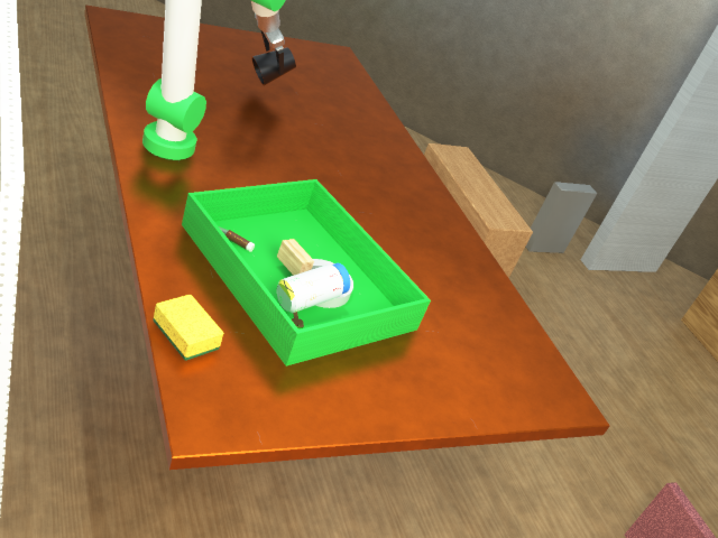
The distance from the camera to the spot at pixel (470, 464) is 2.49 meters.
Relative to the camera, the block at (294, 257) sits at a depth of 1.49 meters.
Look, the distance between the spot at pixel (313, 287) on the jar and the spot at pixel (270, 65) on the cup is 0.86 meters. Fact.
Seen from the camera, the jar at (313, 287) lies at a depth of 1.41 meters.
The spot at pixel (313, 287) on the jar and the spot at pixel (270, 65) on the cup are 0.86 meters apart.
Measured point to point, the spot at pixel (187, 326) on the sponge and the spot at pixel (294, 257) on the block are 0.27 meters apart.
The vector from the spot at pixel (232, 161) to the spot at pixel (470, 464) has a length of 1.25 meters.
